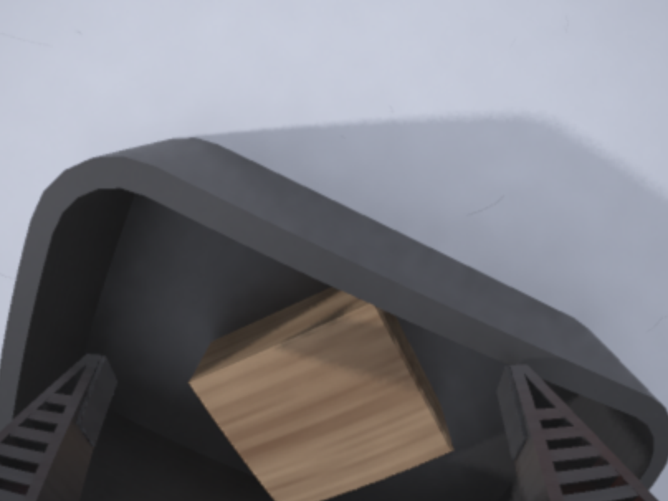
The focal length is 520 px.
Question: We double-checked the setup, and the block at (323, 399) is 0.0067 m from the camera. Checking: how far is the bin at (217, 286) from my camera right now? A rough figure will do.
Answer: About 0.16 m.

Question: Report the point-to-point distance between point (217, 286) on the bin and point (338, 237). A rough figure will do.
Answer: About 0.06 m.

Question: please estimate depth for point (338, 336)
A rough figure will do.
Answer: About 0.13 m.

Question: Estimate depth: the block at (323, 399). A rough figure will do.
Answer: I think there's been a mix-up: it looks like 0.13 m, not 0.0067 m.

